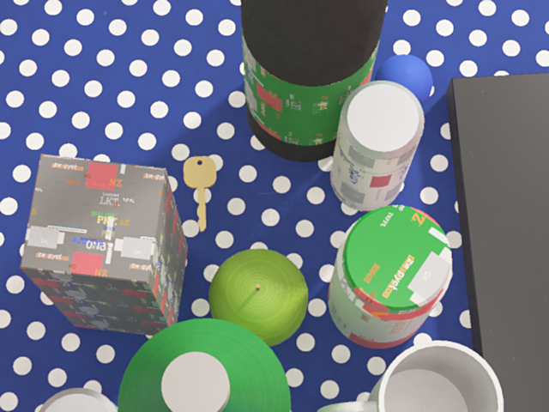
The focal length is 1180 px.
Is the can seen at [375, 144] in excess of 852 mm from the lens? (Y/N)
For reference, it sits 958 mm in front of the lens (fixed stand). Y
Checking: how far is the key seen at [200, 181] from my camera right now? 1124 mm
